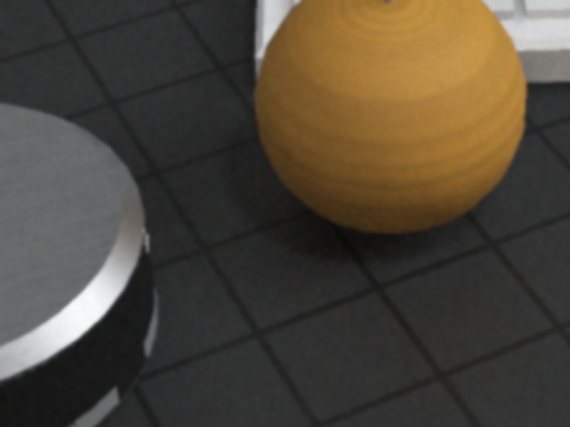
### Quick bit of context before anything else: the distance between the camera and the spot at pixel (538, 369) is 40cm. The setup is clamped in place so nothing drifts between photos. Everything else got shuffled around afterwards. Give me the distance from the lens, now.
The depth of the spot at pixel (538, 369) is 40cm.

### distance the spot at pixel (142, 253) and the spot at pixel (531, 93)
Taking depth into account, the spot at pixel (142, 253) and the spot at pixel (531, 93) are 13.6cm apart.

